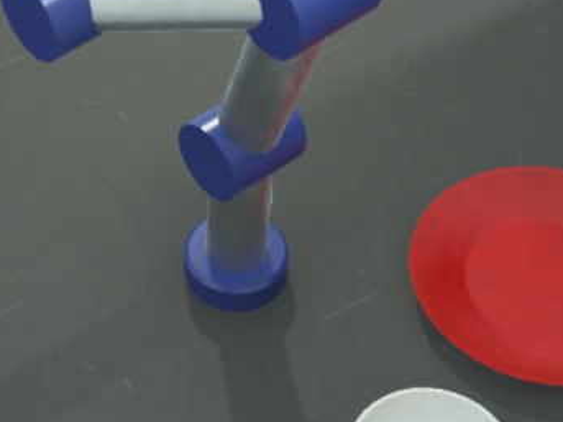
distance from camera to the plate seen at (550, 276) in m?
1.39 meters
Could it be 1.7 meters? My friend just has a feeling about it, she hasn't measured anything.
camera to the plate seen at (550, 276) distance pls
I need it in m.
1.39 meters
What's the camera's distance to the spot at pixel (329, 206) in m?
1.44 meters
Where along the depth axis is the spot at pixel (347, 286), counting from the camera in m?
1.38 meters
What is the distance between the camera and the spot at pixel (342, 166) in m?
1.47 meters
